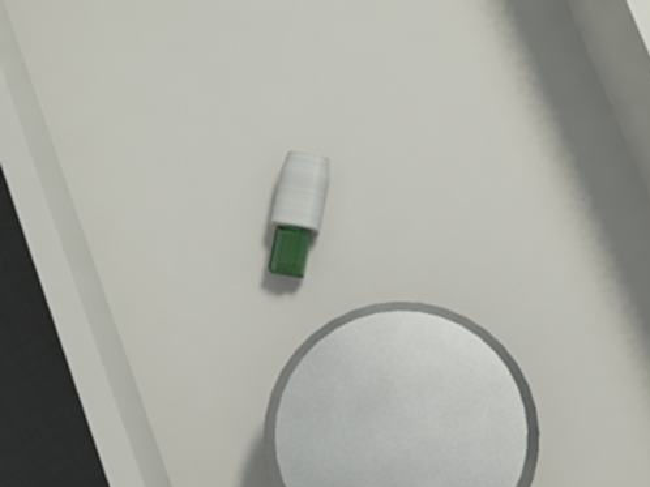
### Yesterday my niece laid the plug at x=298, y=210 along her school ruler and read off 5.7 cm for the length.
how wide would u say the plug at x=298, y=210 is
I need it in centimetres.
Around 2.2 cm.

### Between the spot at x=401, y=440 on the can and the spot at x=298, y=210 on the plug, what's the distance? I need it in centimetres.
Around 12.1 cm.

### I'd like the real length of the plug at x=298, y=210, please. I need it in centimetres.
5.7 cm.

